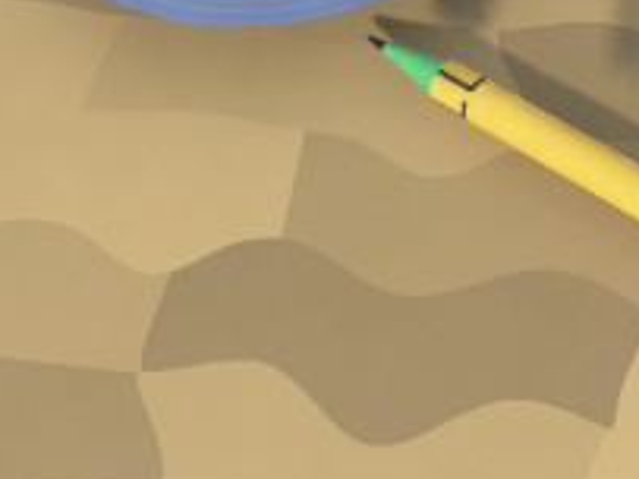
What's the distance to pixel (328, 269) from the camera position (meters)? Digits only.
0.287
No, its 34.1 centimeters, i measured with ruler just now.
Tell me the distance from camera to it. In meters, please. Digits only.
0.341
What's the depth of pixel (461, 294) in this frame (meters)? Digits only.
0.328
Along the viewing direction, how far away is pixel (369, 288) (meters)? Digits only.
0.335
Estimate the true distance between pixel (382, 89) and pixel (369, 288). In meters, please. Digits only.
0.06
